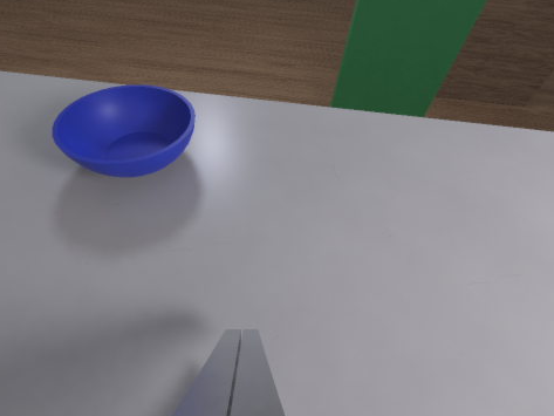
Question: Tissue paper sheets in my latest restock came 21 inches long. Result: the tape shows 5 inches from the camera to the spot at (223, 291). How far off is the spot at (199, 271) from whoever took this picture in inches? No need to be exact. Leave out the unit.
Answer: 5

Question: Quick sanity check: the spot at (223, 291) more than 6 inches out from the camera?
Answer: no

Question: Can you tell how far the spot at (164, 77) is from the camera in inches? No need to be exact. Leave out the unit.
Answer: 48

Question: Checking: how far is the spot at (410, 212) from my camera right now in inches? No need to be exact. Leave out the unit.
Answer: 7

